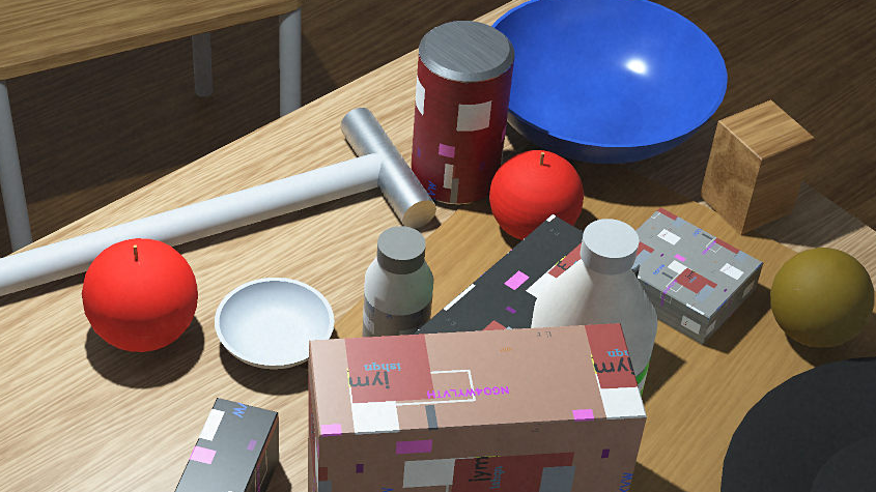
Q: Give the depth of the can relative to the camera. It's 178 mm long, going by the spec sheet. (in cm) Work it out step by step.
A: Actual span ≈ 17.8 cm (as stated)
Edge pixels: (456, 204), (468, 21)
Apparent span = sqrt((468 - 456)^2 + (204 - 21)^2) = 183 px
Focal length ≈ 1640 px
Depth = focal length * actual span / apparent span = 1640 * 17.8 / 183 = 159.5 cm
